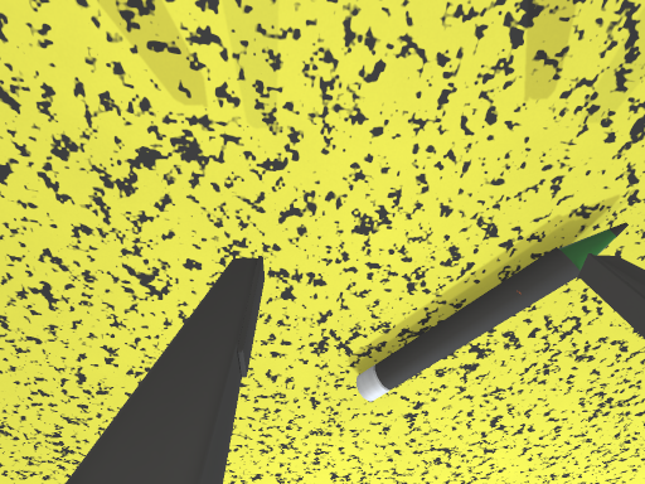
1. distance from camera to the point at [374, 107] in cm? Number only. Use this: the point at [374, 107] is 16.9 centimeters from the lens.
16.9
